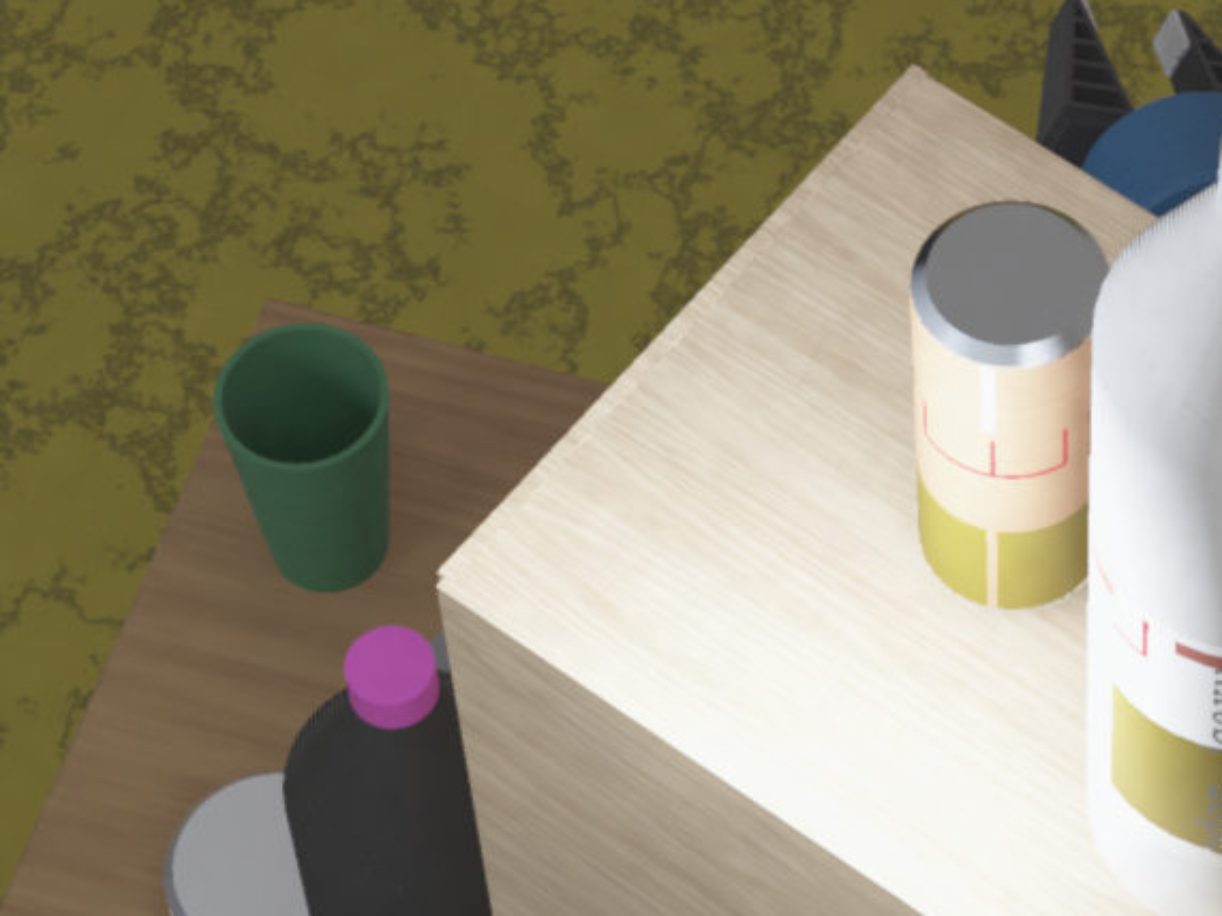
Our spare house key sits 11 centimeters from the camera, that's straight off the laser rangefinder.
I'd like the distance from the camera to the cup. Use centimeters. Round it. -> 234
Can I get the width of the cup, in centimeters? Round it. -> 6
